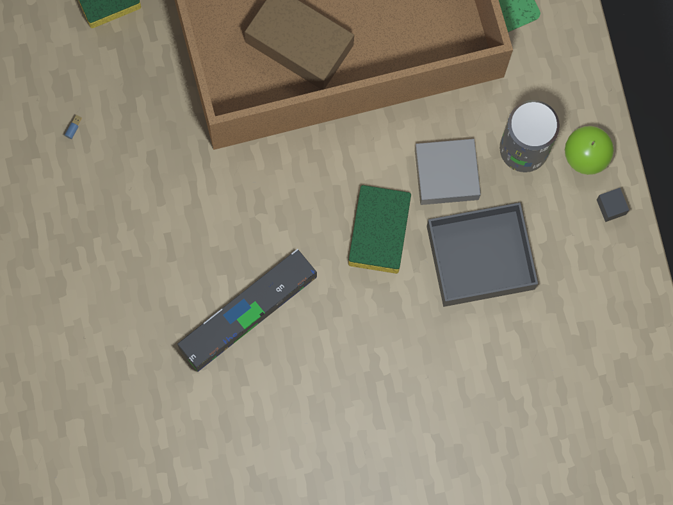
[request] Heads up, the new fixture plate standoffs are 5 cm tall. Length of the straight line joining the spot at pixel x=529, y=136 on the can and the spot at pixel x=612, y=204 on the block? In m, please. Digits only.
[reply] 0.17
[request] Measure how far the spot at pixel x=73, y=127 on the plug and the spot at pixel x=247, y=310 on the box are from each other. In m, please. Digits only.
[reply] 0.34
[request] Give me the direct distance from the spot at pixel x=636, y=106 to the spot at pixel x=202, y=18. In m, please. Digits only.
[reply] 0.95
